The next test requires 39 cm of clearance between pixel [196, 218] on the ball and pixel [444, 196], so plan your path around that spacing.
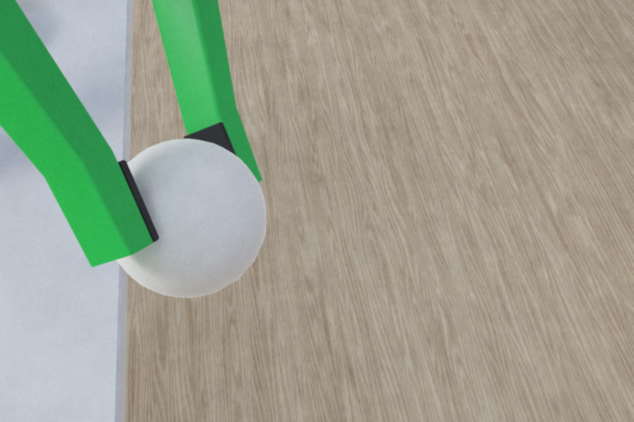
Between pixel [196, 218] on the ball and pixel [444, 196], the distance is 173 cm.
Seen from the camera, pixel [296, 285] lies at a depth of 168 cm.
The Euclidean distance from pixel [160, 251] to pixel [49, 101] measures 4 cm.
